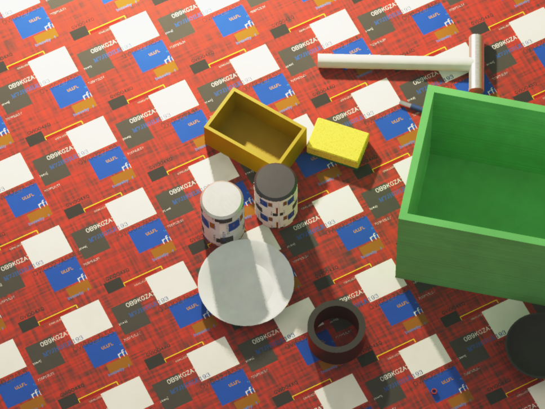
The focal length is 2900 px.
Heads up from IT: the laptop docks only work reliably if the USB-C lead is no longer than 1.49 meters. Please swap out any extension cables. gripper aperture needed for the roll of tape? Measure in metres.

0.1 meters

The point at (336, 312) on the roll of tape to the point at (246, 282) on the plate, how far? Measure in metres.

0.17 meters

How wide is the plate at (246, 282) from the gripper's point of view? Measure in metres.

0.16 meters

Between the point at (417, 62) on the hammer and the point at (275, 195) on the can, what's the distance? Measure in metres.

0.41 meters

